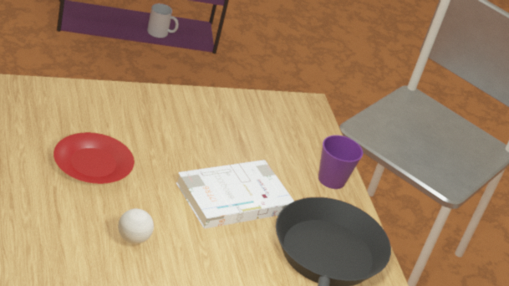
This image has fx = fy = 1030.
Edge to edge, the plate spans 0.5 ft.
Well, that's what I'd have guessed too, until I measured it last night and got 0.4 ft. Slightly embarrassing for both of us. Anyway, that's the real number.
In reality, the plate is 0.4 ft wide.
